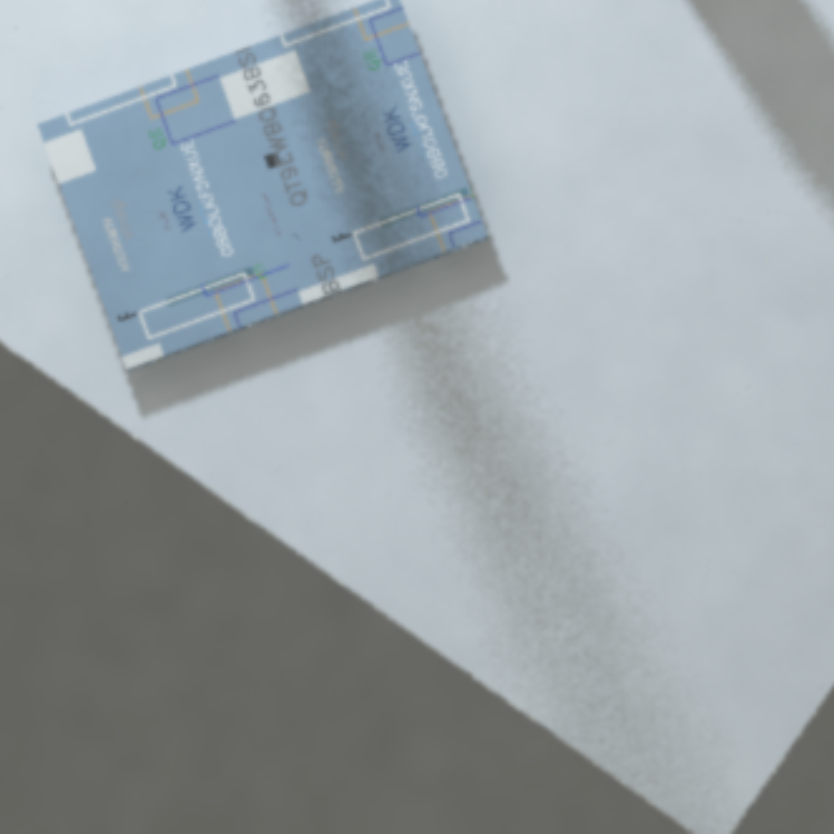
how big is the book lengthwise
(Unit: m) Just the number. 0.25
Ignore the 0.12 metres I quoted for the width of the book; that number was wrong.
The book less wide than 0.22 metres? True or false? True
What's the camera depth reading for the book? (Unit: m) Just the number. 3.15
